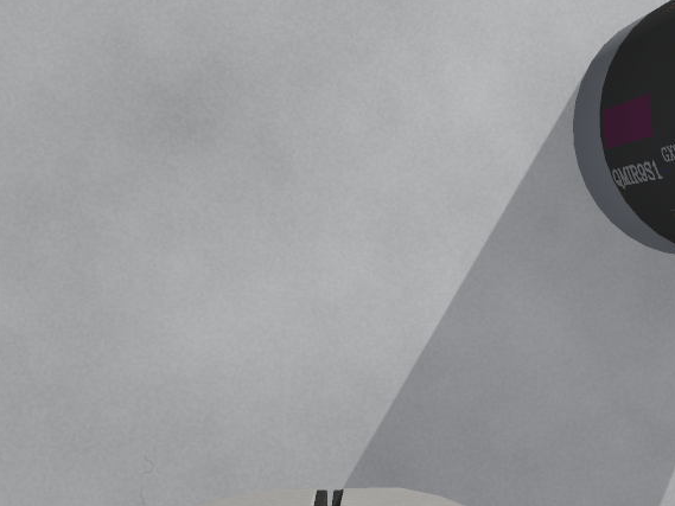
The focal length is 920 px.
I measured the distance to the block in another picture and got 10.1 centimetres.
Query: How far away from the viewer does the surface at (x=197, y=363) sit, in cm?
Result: That's 19.7 centimetres.
